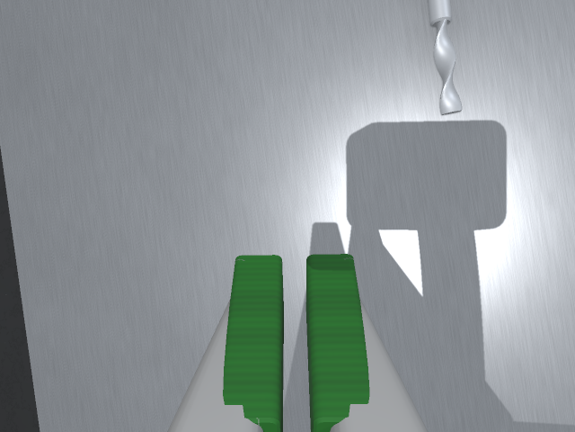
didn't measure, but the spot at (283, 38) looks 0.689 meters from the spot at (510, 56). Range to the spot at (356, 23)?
0.227 meters.
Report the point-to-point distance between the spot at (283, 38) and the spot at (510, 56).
0.104 meters.
